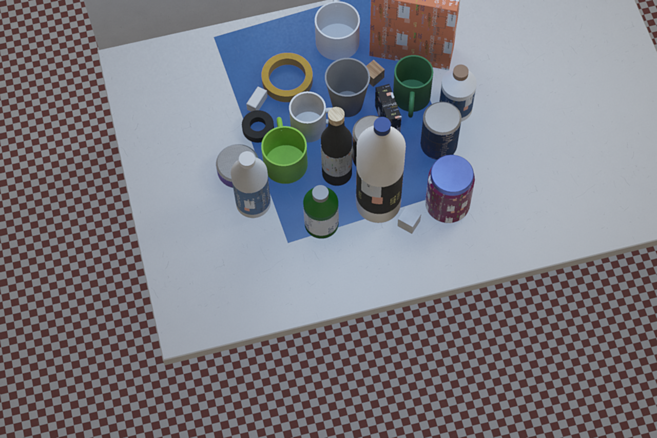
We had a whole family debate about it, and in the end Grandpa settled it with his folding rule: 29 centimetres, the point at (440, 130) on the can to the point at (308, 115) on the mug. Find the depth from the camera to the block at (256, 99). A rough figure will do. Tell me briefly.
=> It's 262 centimetres away.
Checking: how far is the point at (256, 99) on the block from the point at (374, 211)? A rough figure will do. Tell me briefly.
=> Straight line: 35 centimetres.
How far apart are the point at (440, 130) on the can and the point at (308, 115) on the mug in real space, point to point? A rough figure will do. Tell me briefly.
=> I'll go with the given 29 centimetres.
